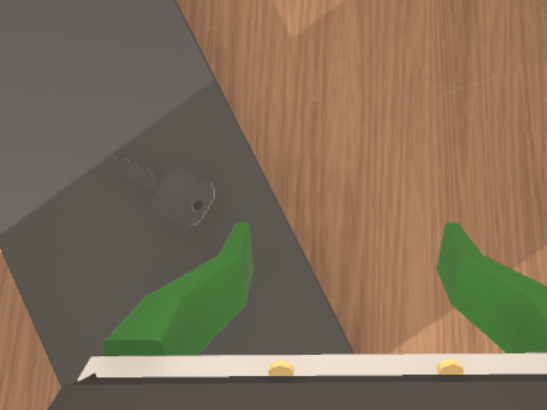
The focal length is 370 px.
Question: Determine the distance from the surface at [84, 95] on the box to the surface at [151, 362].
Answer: 4.2 inches

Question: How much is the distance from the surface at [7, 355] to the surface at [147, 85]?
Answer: 4.5 inches

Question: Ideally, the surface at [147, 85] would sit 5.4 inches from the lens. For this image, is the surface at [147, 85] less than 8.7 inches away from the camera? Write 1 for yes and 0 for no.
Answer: 1

